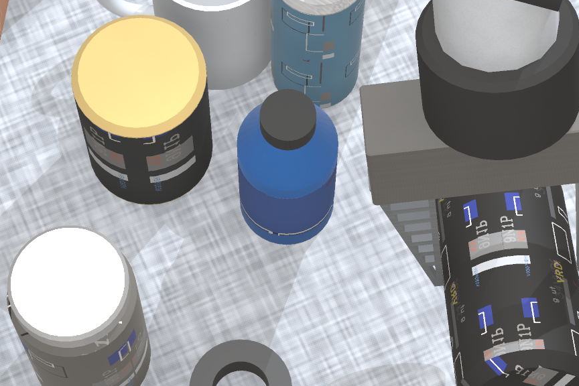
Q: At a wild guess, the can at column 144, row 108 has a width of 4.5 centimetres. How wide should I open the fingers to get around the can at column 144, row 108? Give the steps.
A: Distance ≈ 97.8 cm
Edges: (81, 125), (208, 93)
Size in pixels = sqrt((208 - 81)^2 + (125 - 93)^2) = 131 px
Focal length ≈ 1790 px
Real size = distance * size in pixels / focal length = 97.8 * 131 / 1790 = 7.2 cm
